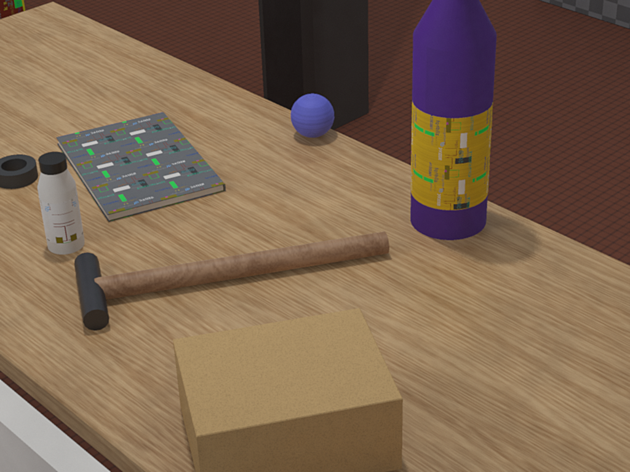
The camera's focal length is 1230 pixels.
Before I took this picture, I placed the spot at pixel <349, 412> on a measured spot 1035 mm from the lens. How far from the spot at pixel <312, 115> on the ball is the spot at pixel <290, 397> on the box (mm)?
Straight-line distance, the spot at pixel <290, 397> on the box to the spot at pixel <312, 115> on the ball: 602 mm.
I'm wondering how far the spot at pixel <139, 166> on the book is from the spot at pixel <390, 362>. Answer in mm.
Taking depth into account, the spot at pixel <139, 166> on the book and the spot at pixel <390, 362> are 487 mm apart.
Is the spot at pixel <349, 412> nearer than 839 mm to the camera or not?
No.
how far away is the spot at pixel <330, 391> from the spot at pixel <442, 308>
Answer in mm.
The straight-line distance between the spot at pixel <442, 308> and the spot at pixel <330, 391> is 269 mm.
